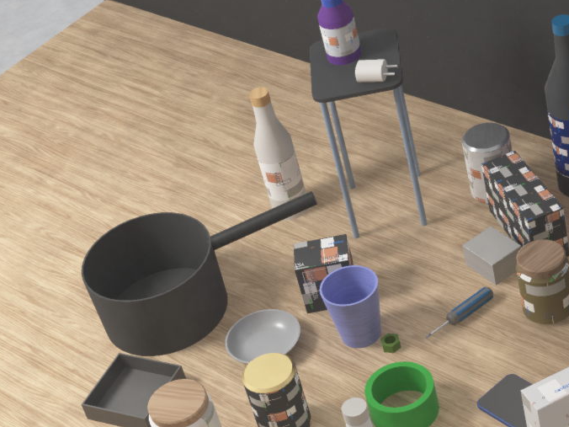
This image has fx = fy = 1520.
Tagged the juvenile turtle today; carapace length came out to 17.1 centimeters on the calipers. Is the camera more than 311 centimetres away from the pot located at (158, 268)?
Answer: No.
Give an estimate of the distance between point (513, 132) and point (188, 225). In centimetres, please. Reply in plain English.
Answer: 57 centimetres or so.
